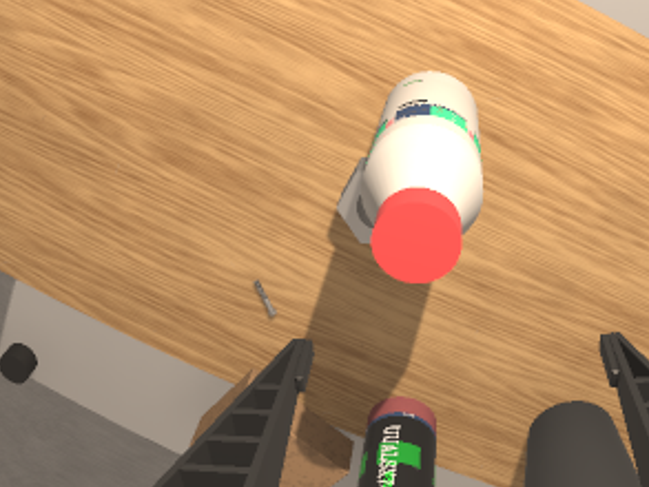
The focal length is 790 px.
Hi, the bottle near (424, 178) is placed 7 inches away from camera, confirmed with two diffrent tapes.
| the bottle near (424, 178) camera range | 7 inches |
